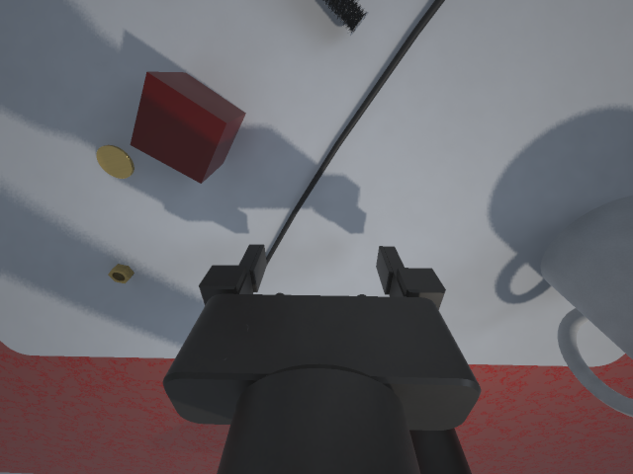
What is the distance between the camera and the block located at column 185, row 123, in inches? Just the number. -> 3.9
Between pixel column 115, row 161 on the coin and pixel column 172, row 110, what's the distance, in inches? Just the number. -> 2.8
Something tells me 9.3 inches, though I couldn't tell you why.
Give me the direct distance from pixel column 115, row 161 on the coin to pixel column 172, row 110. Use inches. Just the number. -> 2.8
